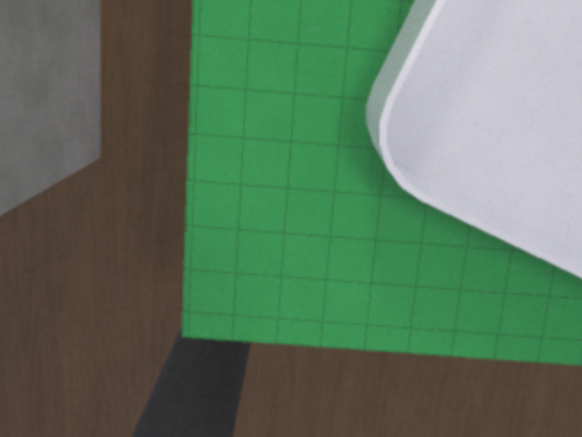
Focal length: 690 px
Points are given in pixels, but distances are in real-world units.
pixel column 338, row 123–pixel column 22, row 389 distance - 38.4 inches.
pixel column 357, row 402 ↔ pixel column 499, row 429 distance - 10 inches.
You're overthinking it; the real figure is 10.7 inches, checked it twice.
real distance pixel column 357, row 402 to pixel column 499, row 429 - 10.7 inches.
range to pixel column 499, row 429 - 50.1 inches.
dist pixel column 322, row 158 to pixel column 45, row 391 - 39.8 inches.
